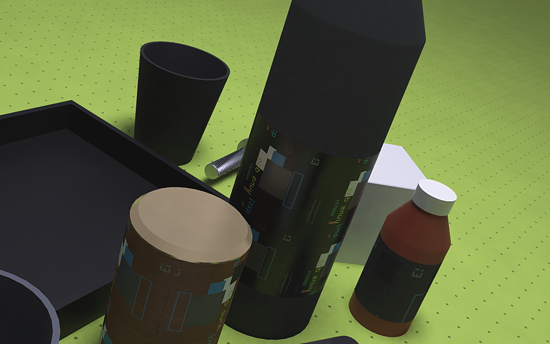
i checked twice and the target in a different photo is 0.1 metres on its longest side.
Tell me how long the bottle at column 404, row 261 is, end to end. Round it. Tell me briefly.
Probably 0.13 metres.

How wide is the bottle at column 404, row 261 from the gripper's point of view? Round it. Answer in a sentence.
I'd estimate 0.05 metres.

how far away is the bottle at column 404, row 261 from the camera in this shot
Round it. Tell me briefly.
Estimated at 0.51 metres.

